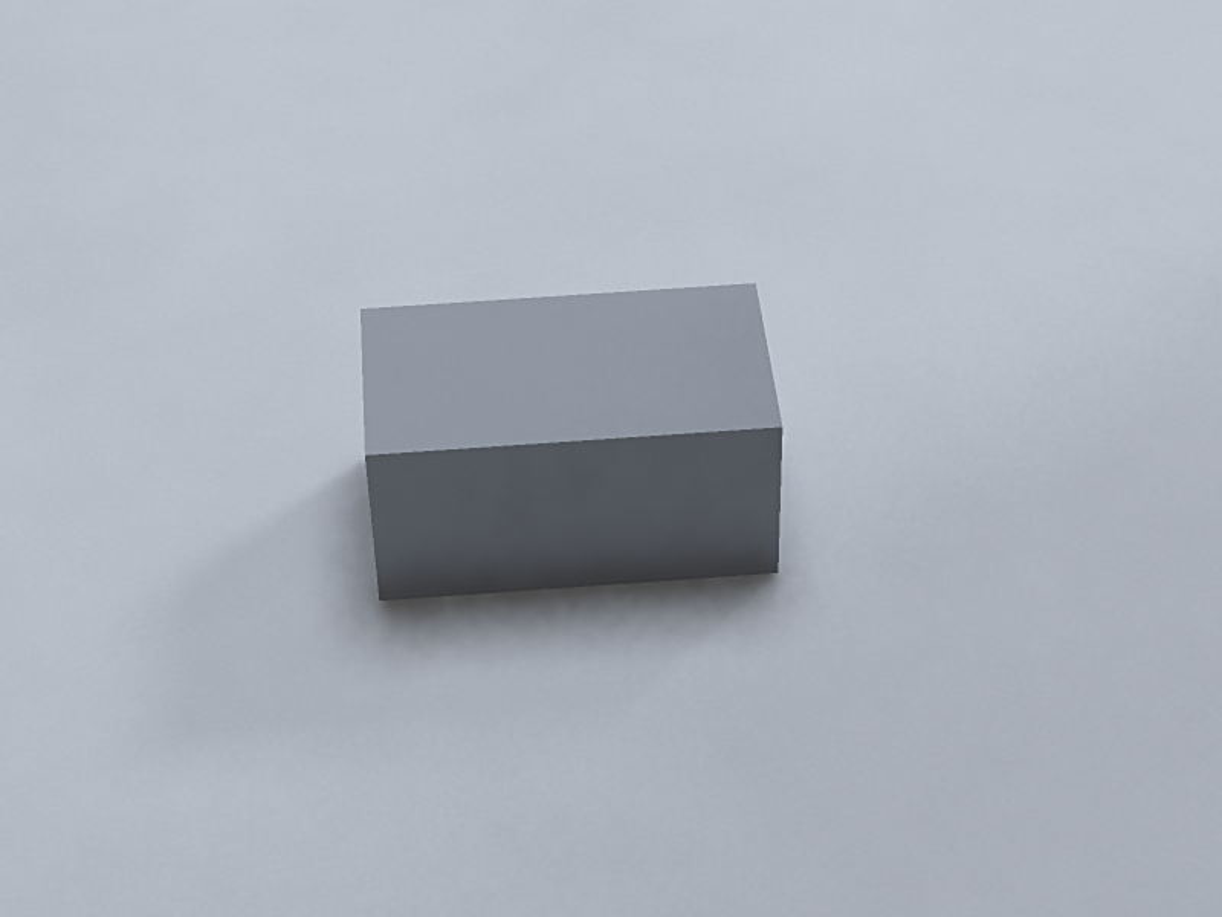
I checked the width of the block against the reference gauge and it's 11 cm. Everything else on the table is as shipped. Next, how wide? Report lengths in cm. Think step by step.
True size ≈ 11.0 cm, as given
No estimate is needed, so the answer is 11.0 cm.
